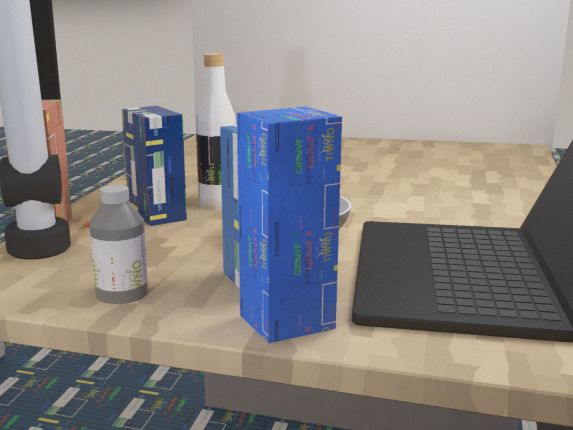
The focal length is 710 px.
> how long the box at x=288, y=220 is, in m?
0.217
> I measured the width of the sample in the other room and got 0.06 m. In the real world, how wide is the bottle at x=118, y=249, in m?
0.057
